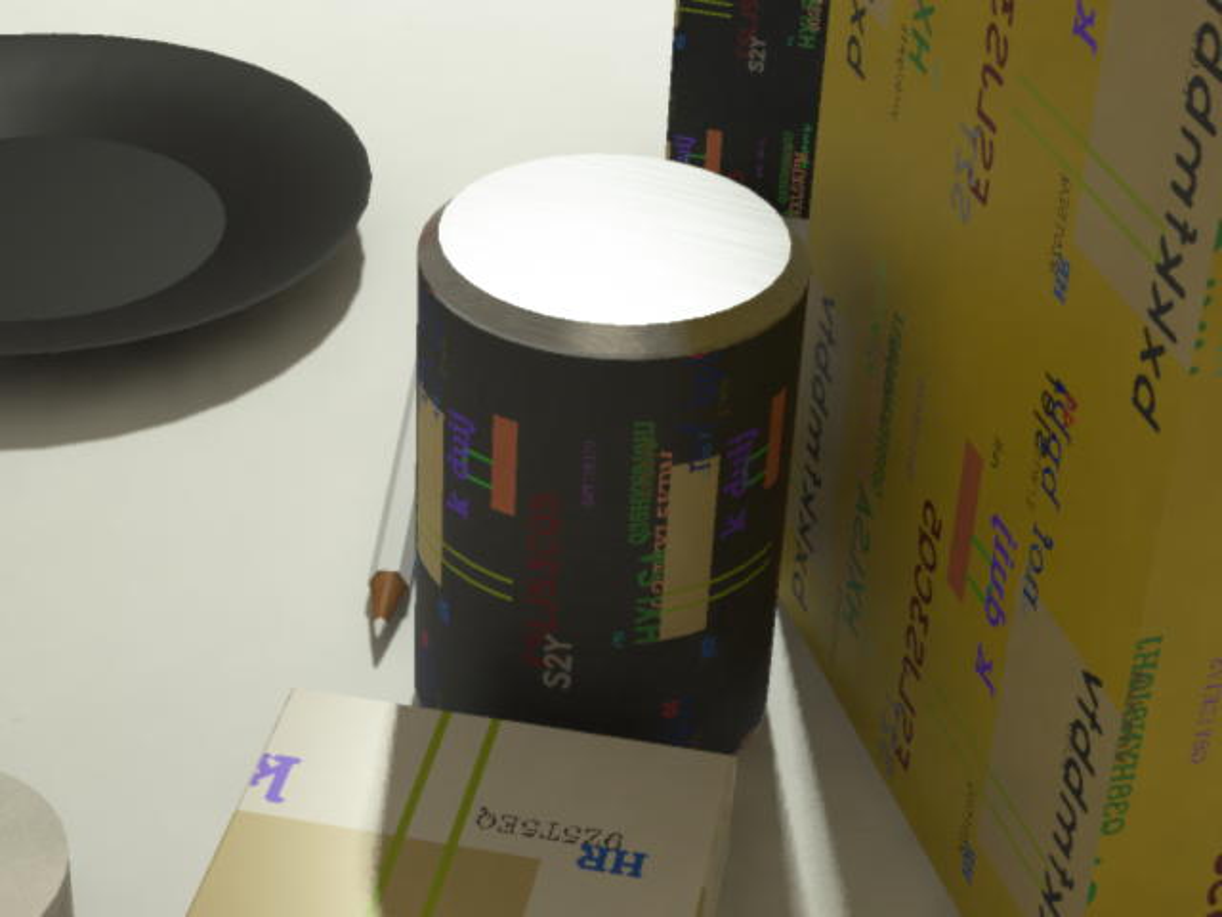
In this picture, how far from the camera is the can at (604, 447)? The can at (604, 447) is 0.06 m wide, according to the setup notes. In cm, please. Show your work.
Physical size = 6.0 cm (your figure)
Edge pixels: (417, 429), (789, 466)
Size in pixels = √((789 − 417)² + (466 − 429)²) = 374 px
Focal length ≈ 2650 px
Distance = focal length × physical size / size in pixels = 2650 × 6.0 / 374 = 42.5 cm
